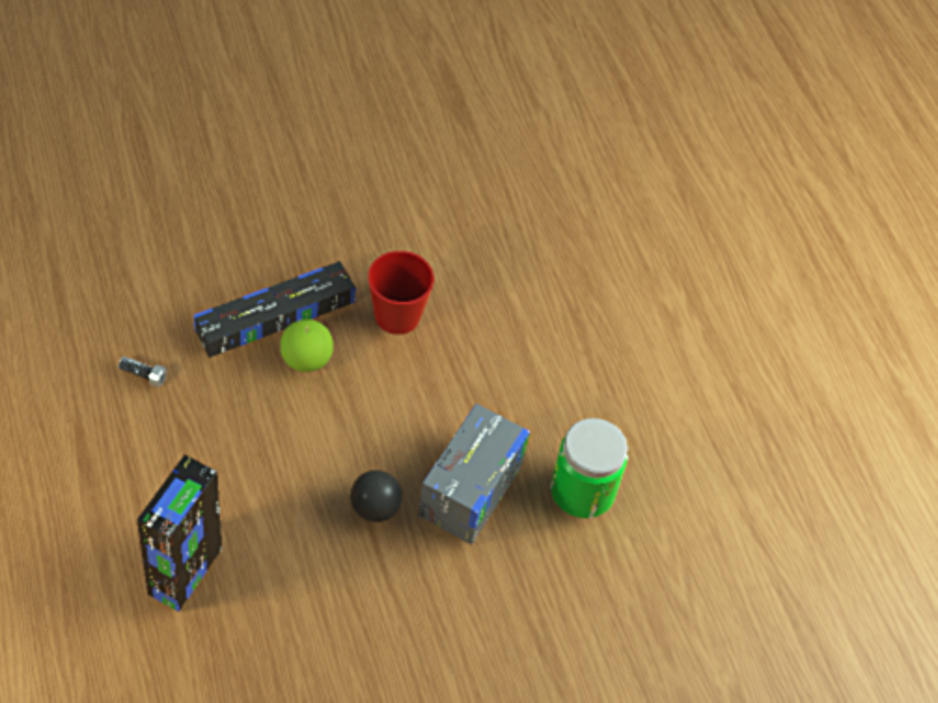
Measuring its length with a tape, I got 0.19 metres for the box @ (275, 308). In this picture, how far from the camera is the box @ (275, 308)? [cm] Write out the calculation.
Physical span ≈ 19.0 cm (given)
Endpoints: (199, 337), (351, 280)
Apparent span = √((351 − 199)² + (337 − 280)²) = 162 px
Focal length ≈ 1690 px
Distance = focal length × physical span / apparent span = 1690 × 19.0 / 162 = 198.2 cm
